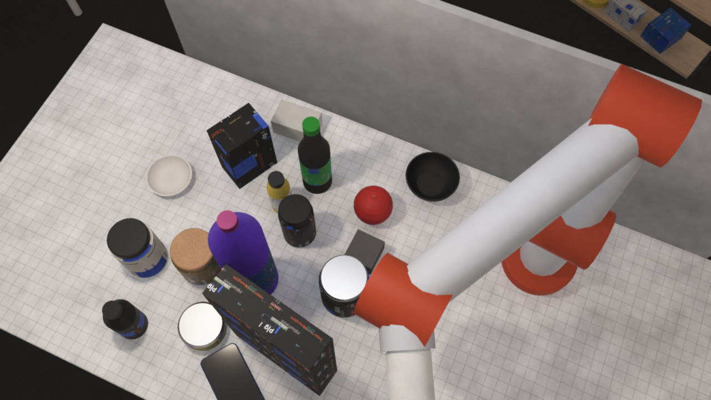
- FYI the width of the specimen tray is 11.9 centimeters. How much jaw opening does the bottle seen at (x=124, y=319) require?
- Somewhere near 5.1 centimeters.
